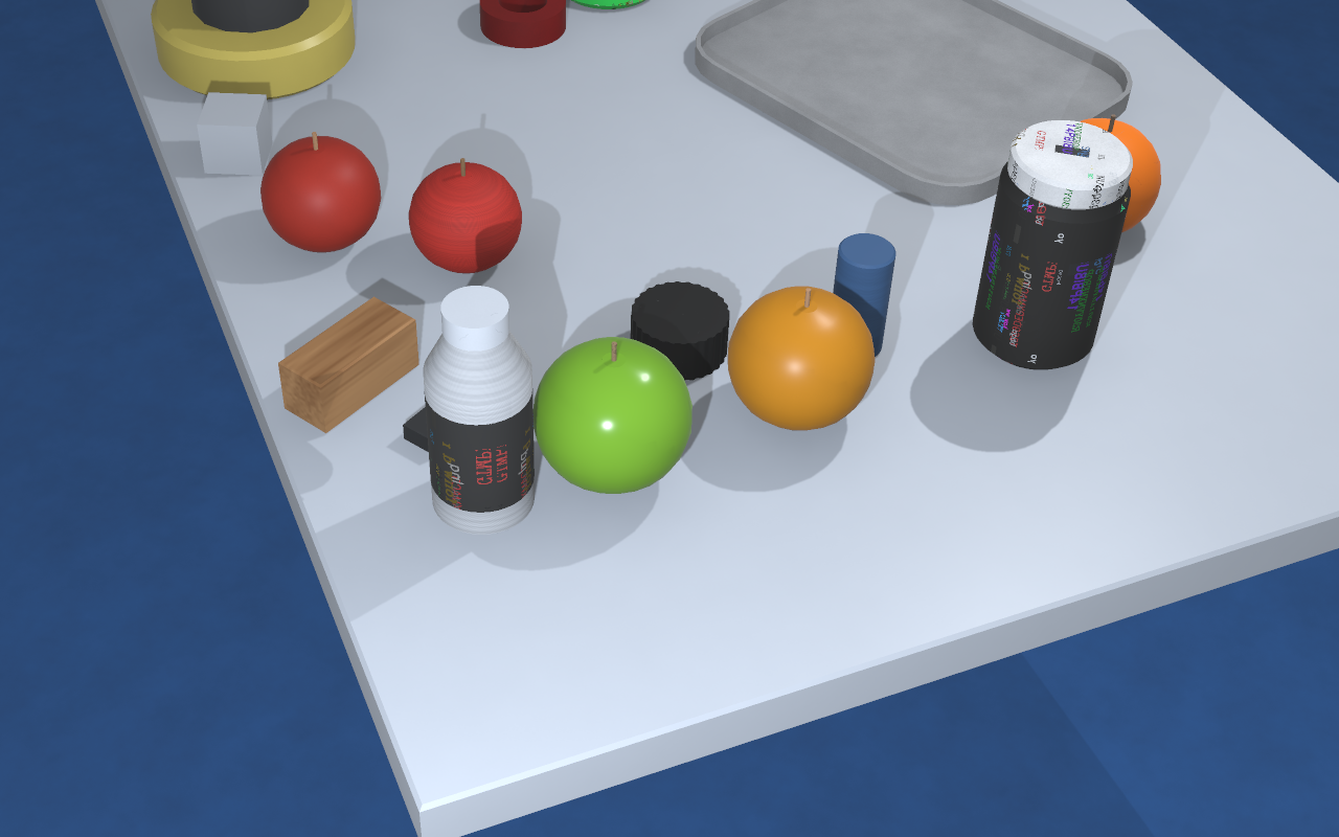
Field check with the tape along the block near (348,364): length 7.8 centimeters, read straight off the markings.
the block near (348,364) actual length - 7.8 centimeters
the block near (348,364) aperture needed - 4.2 centimeters
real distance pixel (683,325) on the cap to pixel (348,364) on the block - 17.3 centimeters
